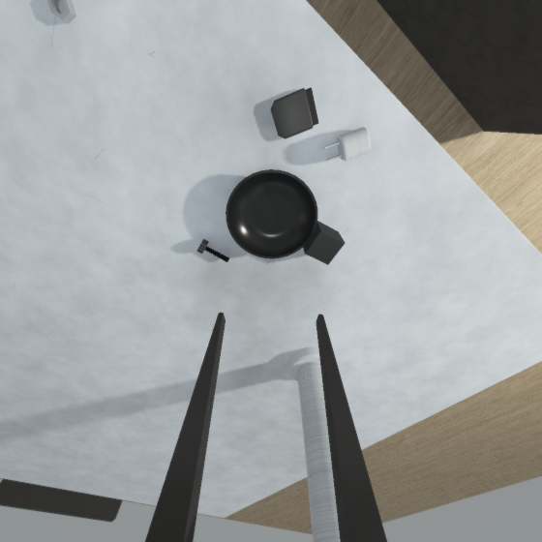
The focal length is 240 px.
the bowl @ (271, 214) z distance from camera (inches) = 11.9
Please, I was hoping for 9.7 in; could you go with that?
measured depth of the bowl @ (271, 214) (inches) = 11.9
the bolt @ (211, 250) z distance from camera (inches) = 12.7
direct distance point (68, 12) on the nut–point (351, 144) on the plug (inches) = 10.7
